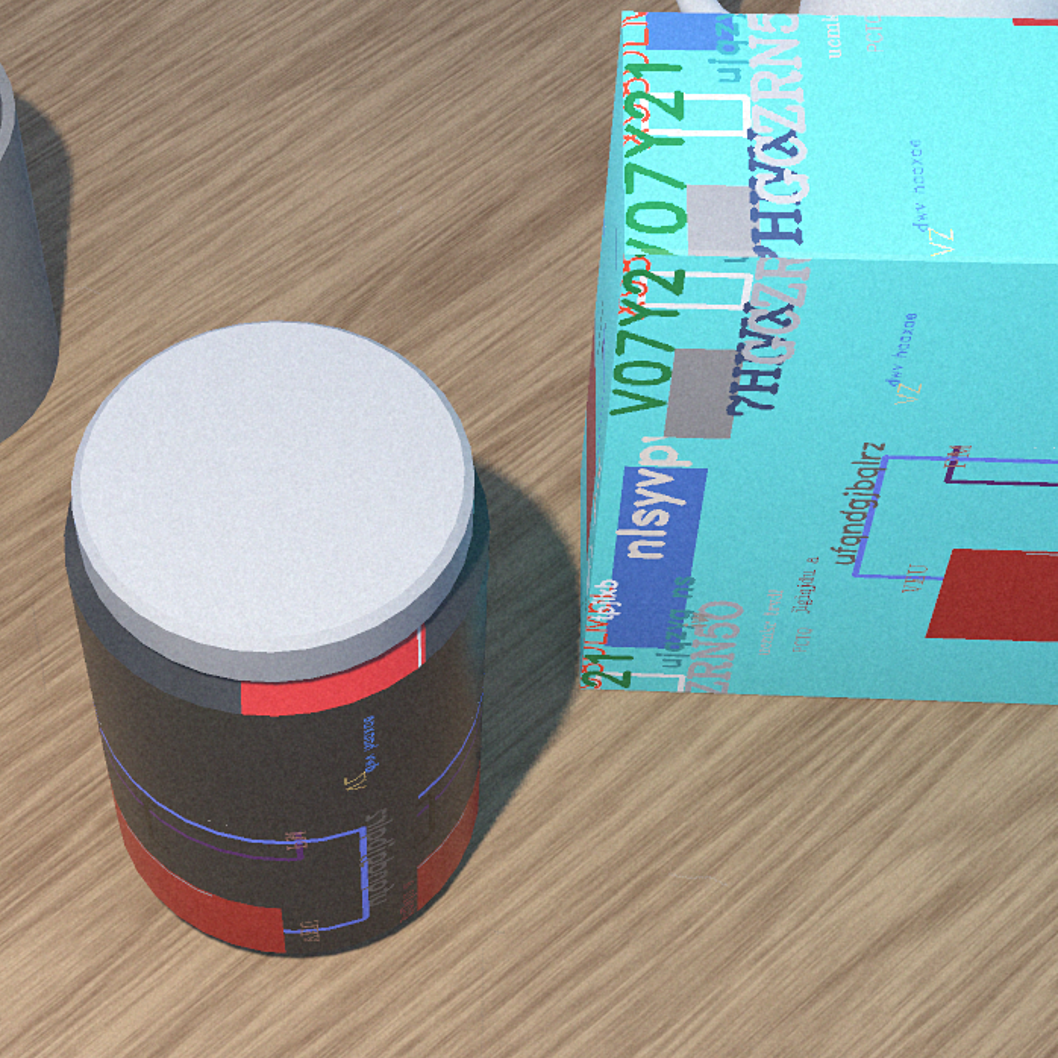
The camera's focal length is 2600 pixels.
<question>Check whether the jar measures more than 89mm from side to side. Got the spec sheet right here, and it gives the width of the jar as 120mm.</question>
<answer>yes</answer>
